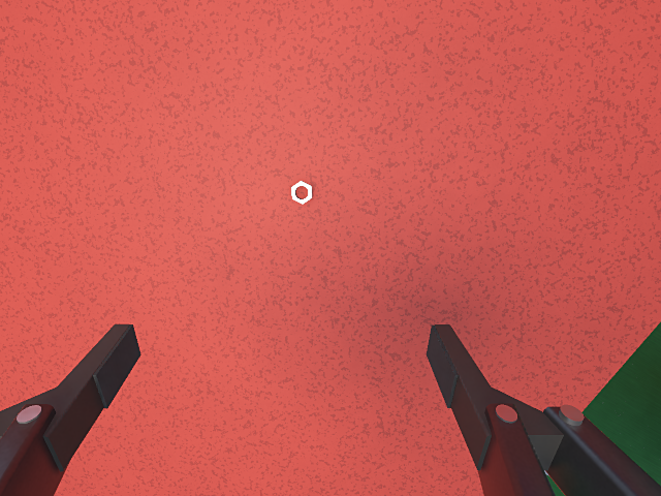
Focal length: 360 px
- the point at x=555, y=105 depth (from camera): 22.3 centimetres.
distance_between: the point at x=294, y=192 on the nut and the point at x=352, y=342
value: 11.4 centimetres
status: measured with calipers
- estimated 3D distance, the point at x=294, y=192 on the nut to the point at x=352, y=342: 11.4 centimetres.
